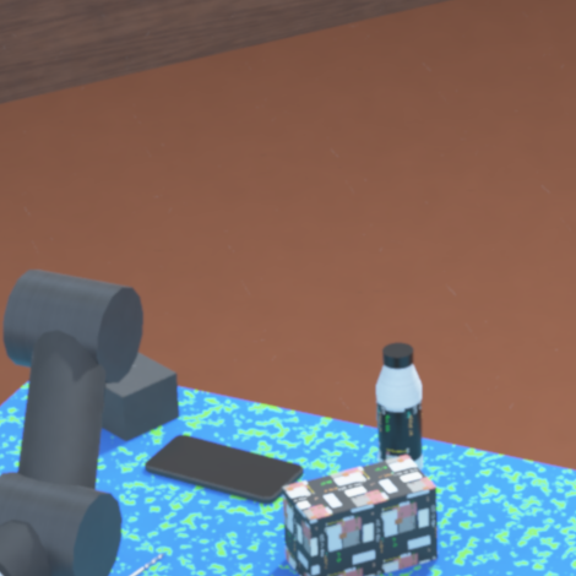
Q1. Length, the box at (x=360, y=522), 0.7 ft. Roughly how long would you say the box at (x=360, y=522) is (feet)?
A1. 0.7 ft end to end.

